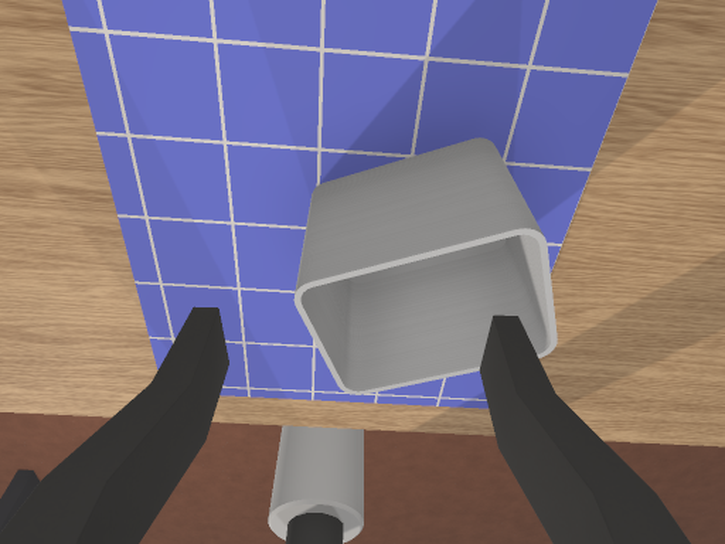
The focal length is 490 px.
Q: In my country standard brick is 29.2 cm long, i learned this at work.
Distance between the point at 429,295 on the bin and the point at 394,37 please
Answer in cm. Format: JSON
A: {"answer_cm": 13.3}
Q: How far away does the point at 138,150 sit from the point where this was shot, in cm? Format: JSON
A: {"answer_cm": 25.4}
